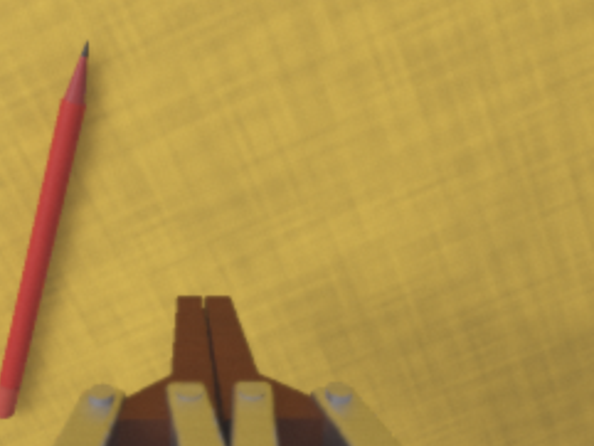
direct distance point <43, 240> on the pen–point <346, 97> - 10 centimetres
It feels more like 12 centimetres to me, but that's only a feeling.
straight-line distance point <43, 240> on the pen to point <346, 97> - 10 centimetres
